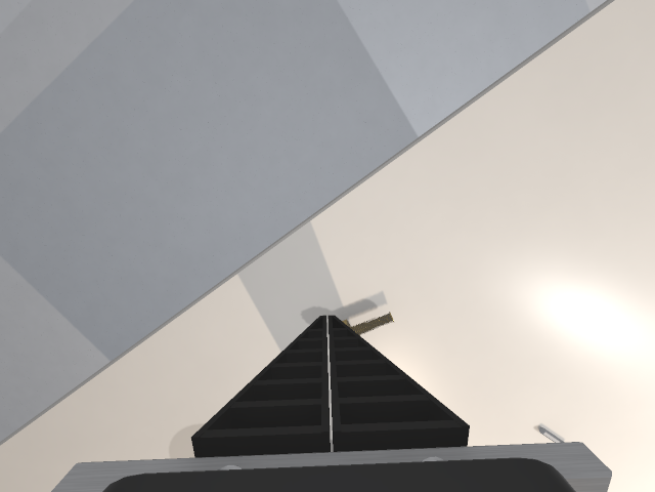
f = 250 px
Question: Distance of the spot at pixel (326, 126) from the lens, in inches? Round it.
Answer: Close to 30in.

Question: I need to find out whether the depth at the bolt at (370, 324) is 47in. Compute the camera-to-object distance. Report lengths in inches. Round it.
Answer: Looks like 8in.

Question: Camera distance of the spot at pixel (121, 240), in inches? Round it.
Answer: About 33in from the camera.

